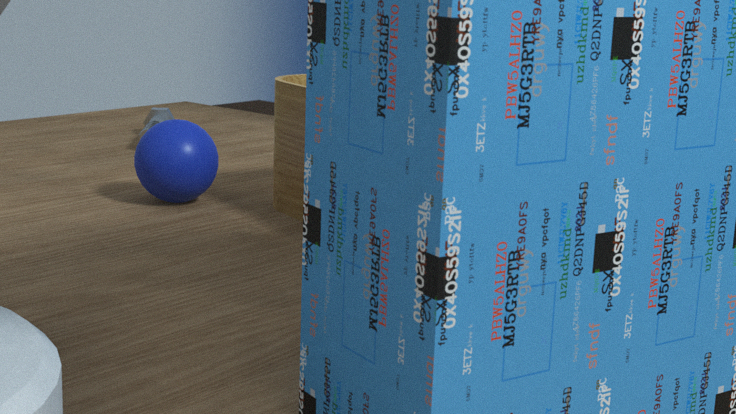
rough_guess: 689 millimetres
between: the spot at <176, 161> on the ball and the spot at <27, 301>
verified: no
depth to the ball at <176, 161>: 552 millimetres.
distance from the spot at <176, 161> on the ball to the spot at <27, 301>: 155 millimetres.
